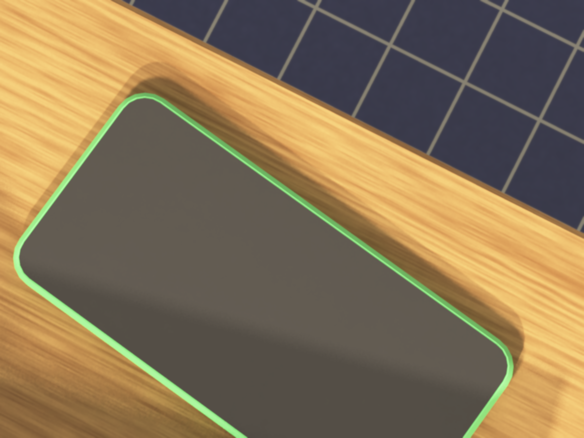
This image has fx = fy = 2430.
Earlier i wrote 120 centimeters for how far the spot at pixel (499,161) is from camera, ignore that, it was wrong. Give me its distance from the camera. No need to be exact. 157 centimeters
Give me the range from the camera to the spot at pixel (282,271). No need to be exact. 79 centimeters
